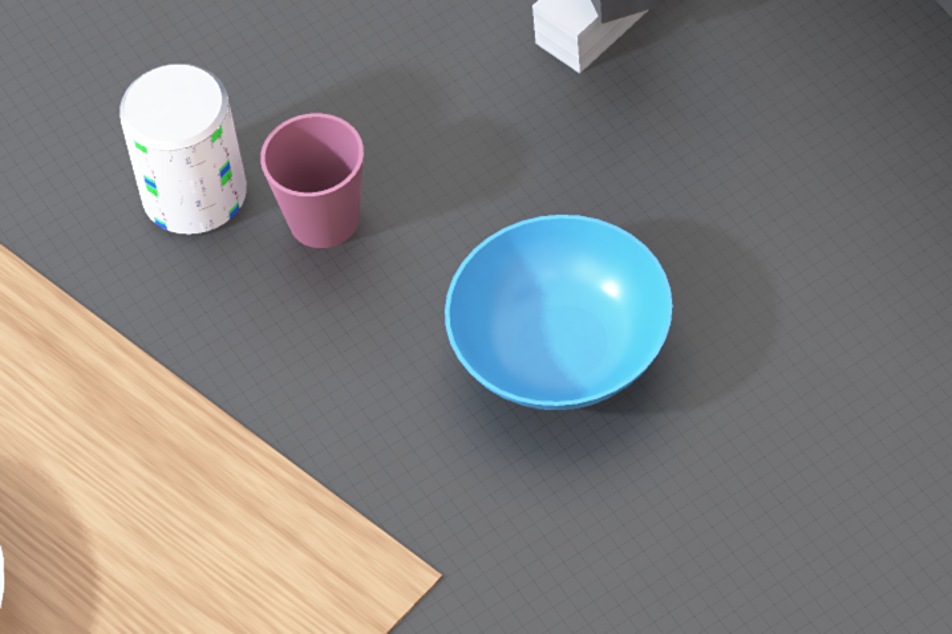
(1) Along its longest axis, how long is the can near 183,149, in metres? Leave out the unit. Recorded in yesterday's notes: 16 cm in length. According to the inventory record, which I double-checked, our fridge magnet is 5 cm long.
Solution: 0.16
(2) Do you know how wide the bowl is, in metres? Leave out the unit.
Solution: 0.2
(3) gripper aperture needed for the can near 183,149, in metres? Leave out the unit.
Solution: 0.09
